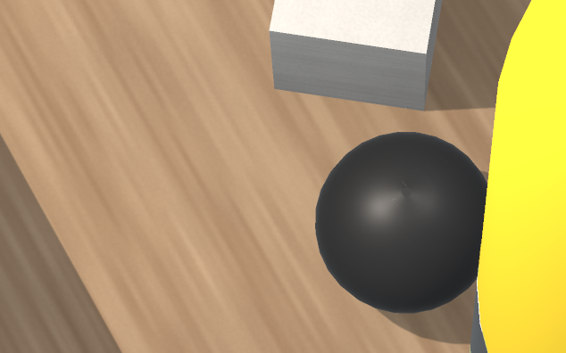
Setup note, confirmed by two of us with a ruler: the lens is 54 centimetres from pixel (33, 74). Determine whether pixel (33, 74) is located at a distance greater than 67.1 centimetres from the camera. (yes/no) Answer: no
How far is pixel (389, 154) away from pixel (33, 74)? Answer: about 7.6 centimetres
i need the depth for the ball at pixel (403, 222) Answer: about 49.6 centimetres
